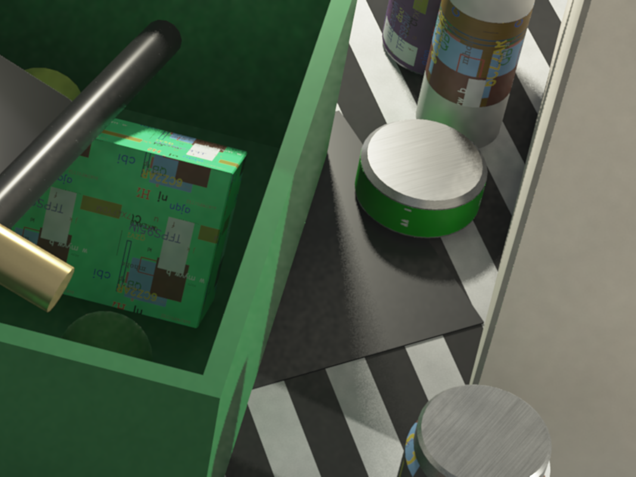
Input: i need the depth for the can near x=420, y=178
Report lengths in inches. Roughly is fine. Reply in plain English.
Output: The distance from the camera to the can near x=420, y=178 is 58 inches.
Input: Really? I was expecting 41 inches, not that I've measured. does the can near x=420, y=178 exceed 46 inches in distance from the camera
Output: yes
